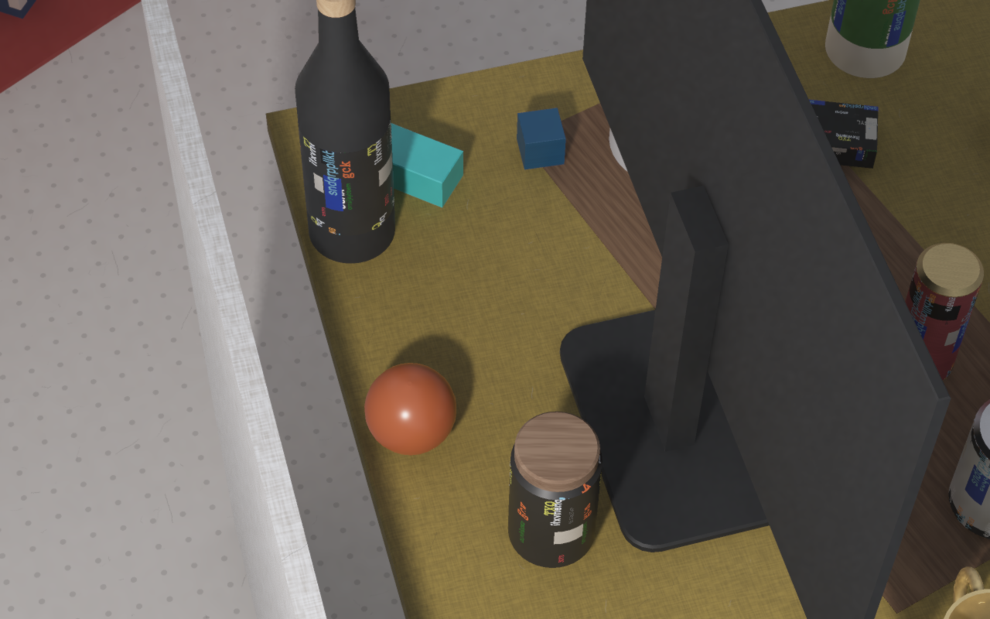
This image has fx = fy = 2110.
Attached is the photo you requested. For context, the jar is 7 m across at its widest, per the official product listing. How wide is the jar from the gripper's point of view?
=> I think there's been a mix-up: it looks like 7 cm, not 7 m.
